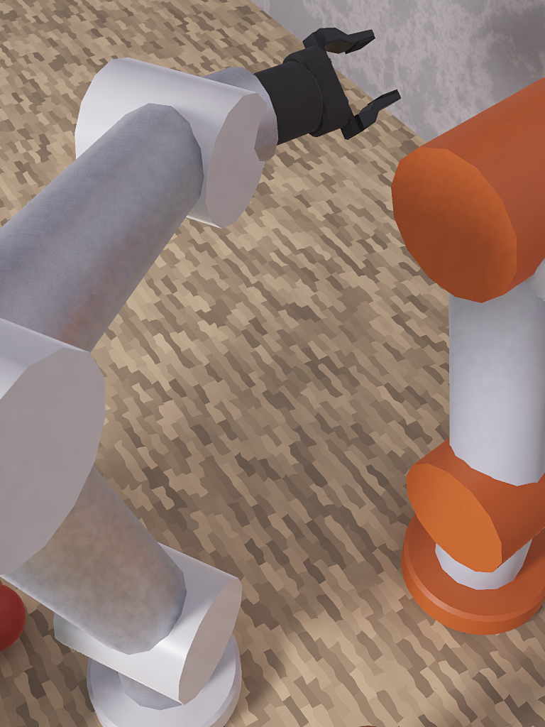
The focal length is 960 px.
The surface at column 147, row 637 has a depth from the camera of 27 inches.
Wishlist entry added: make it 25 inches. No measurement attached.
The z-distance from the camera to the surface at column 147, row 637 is 27 inches.
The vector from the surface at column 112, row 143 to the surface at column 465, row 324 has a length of 11 inches.
